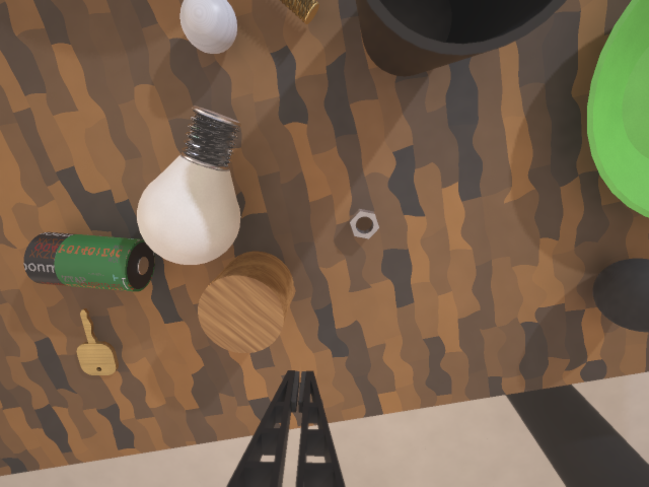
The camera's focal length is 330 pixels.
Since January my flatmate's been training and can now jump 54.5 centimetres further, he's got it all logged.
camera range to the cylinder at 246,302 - 18.5 centimetres.
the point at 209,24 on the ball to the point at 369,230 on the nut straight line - 13.7 centimetres.
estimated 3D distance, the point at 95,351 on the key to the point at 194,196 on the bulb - 16.8 centimetres.
